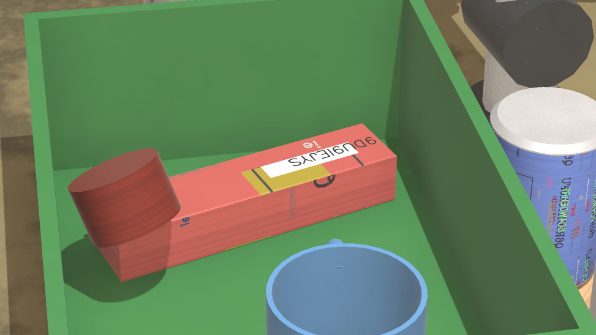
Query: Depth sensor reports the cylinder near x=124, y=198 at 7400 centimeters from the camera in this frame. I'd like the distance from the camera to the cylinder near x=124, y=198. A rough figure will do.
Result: About 92 centimeters, going by the photo. Is 7400 centimeters a typo?
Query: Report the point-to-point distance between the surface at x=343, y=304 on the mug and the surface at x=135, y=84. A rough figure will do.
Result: 26 centimeters
